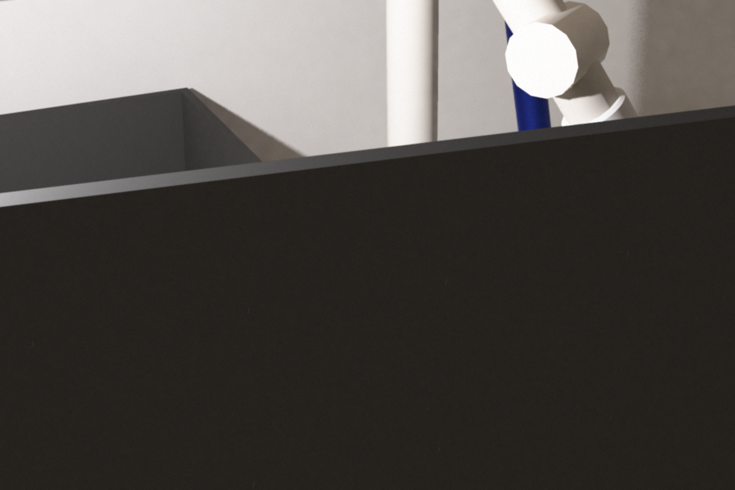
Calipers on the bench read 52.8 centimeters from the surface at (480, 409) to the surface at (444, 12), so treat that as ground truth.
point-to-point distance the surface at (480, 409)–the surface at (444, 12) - 52.8 centimeters
